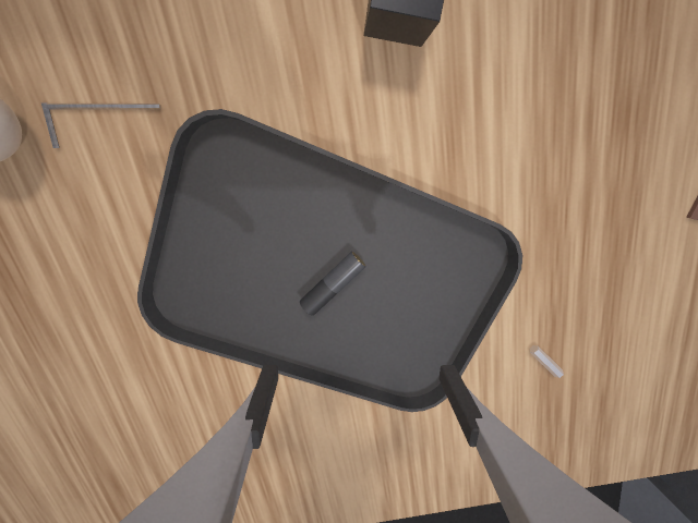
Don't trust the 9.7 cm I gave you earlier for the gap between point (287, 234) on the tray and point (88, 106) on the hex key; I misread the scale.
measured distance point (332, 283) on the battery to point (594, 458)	29.7 cm
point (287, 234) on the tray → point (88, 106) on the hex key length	13.3 cm
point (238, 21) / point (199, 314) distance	18.3 cm
